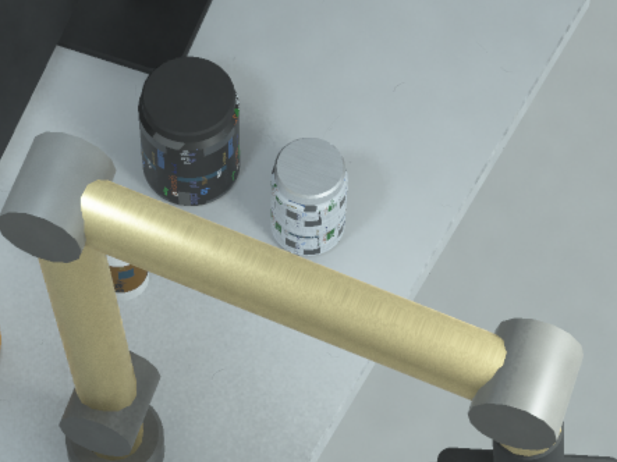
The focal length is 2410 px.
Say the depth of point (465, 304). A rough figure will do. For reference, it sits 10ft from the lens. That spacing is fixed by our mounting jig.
10ft

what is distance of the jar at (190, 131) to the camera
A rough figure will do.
Roughly 7ft

